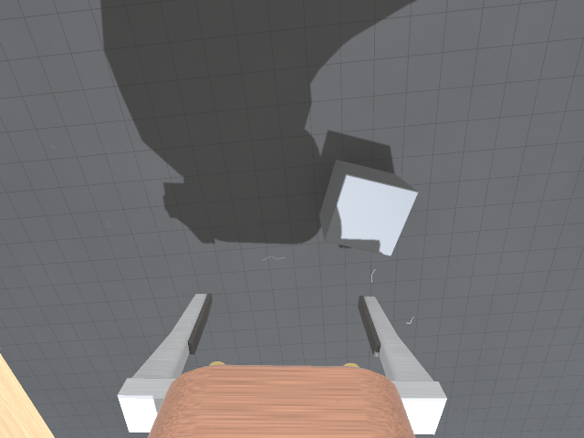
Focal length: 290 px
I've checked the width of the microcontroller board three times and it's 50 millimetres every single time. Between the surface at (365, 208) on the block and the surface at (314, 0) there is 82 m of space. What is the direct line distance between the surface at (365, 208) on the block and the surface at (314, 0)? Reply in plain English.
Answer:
82 m can't be right. It looks like about 82 millimetres.
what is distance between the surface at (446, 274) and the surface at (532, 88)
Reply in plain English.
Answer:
I'd say 93 millimetres.
